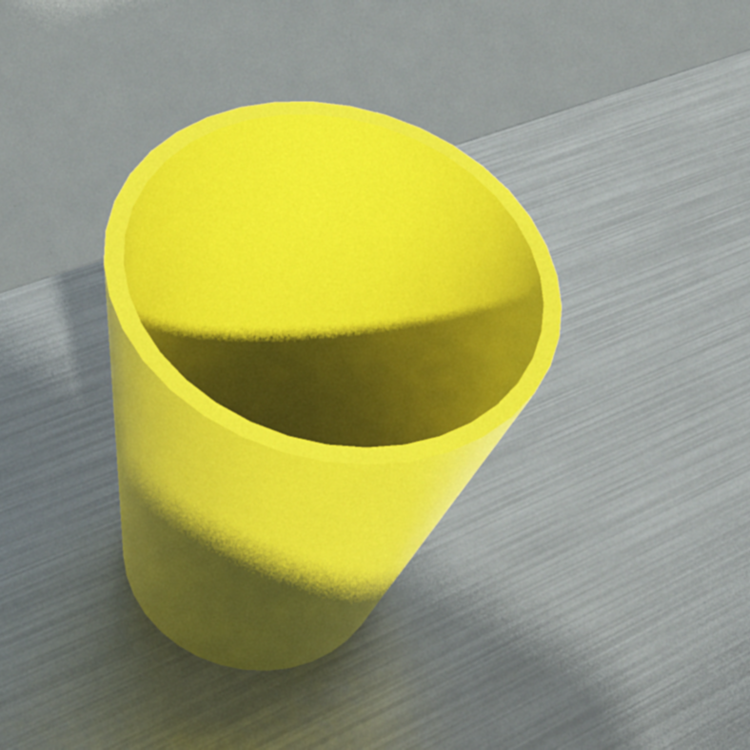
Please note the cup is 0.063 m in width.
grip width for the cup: 0.063 m
